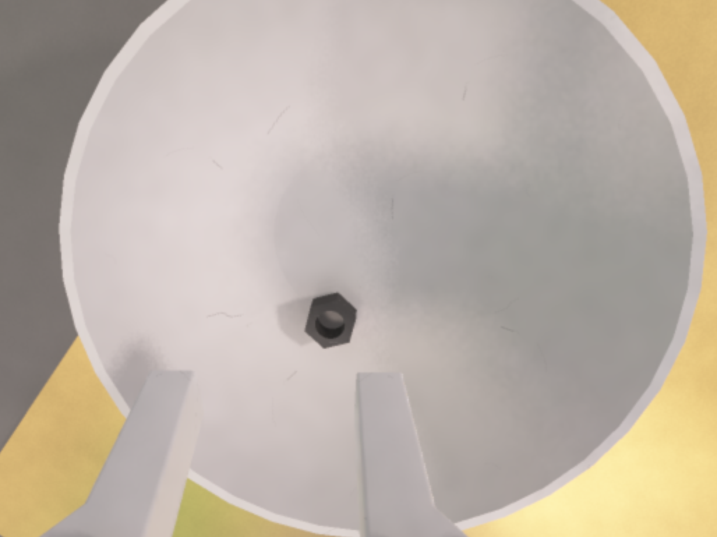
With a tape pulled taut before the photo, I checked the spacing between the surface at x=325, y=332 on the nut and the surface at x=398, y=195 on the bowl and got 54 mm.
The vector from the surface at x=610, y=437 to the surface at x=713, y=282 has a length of 79 mm.
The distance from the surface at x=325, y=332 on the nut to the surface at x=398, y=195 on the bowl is 54 mm.
